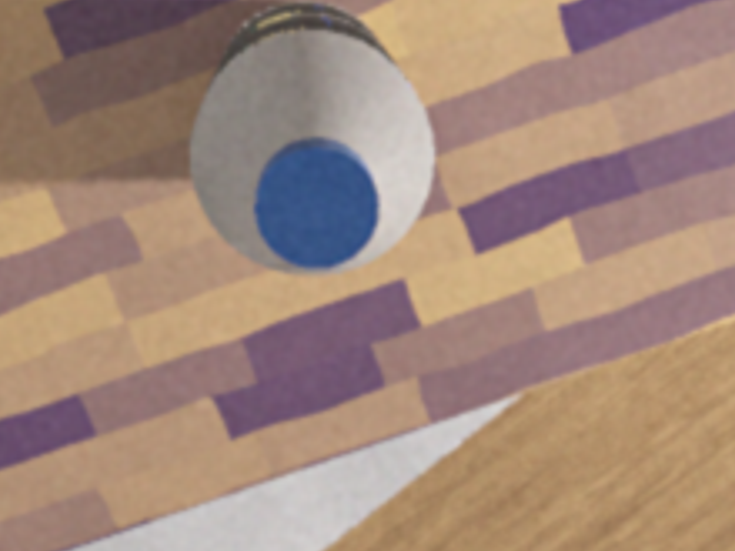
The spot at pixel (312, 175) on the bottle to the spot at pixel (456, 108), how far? 0.202m.
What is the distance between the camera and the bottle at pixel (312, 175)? 0.285m.
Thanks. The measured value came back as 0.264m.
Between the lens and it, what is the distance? 0.264m.
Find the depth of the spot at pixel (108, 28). 0.425m.
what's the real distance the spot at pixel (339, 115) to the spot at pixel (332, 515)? 0.241m.
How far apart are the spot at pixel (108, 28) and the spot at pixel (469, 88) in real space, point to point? 0.132m.
